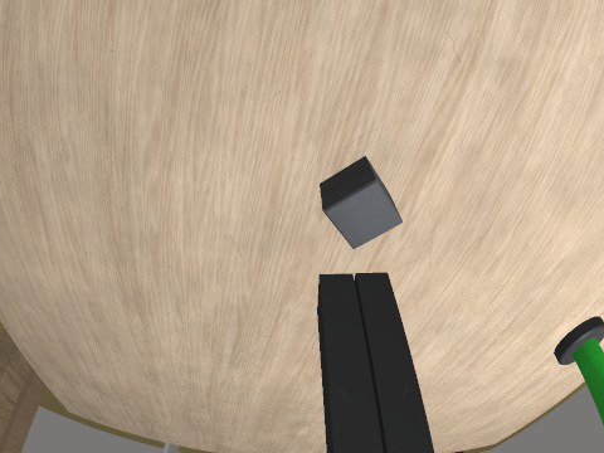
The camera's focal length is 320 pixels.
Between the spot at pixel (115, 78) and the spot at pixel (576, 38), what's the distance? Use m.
Straight line: 0.284 meters.

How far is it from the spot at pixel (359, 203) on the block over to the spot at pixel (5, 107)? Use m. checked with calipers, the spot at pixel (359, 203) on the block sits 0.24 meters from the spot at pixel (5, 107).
Straight line: 0.24 meters.

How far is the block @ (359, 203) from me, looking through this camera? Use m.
0.155 meters from the camera.

